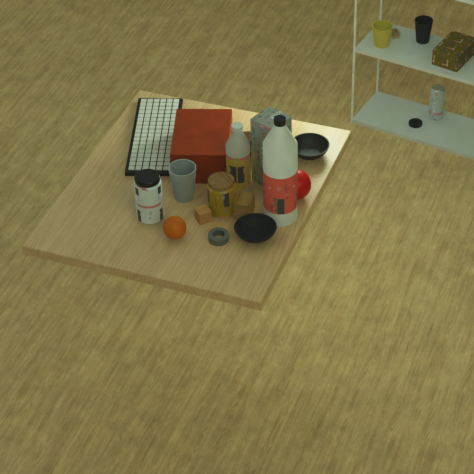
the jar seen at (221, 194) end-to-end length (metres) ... 0.12
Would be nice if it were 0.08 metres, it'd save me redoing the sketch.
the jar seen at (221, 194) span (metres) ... 0.12
